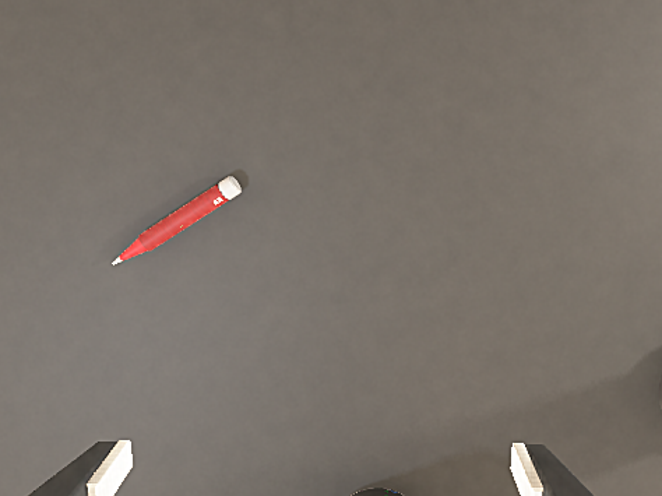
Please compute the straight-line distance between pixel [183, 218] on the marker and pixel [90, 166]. 7.3 cm
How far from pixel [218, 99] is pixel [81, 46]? 9.2 cm
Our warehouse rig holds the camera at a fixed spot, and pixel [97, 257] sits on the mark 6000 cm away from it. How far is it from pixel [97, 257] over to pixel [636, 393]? 39.3 cm
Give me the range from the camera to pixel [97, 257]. It looks closer to 41.1 cm, so I'd double-check that 6000 cm.
